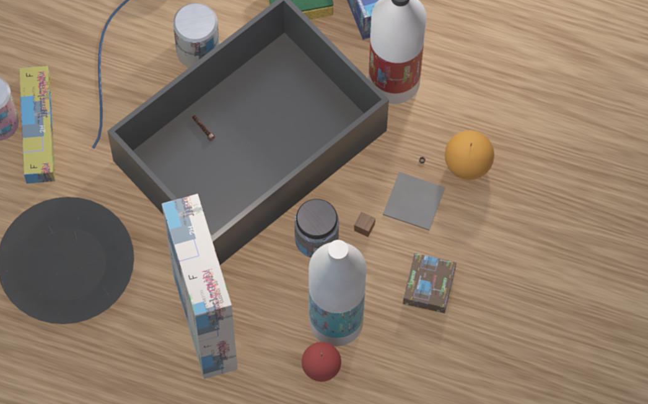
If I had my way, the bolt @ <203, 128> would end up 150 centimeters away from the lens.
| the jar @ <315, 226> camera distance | 367 centimeters |
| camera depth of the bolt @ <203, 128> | 383 centimeters |
